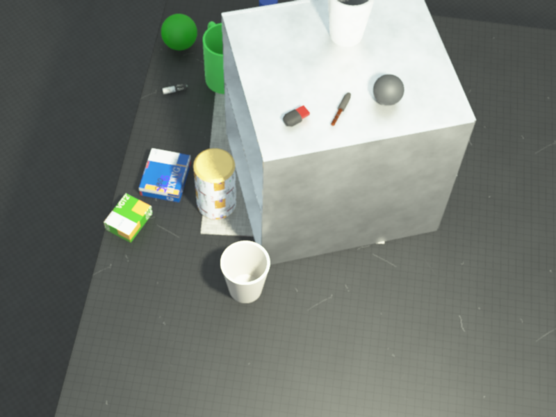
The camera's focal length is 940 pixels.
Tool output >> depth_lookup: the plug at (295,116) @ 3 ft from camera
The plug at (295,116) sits 3 ft from the camera.
